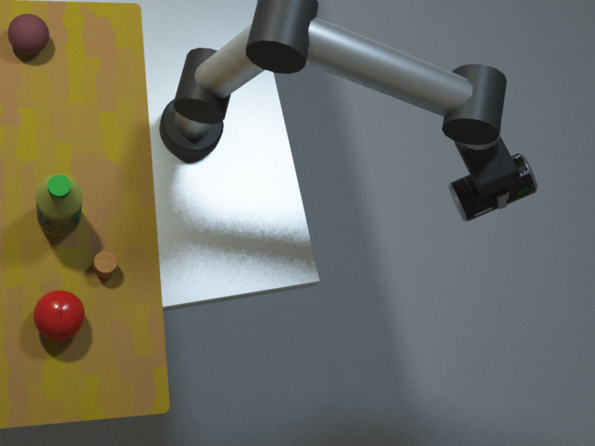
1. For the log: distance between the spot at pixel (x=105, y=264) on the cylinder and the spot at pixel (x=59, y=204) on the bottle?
0.12 m
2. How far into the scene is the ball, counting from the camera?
1.35 m
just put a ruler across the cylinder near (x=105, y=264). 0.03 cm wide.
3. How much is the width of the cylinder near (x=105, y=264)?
Roughly 0.03 m. The 0.03 cm figure must have the wrong number or unit.
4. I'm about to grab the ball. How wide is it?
0.06 m
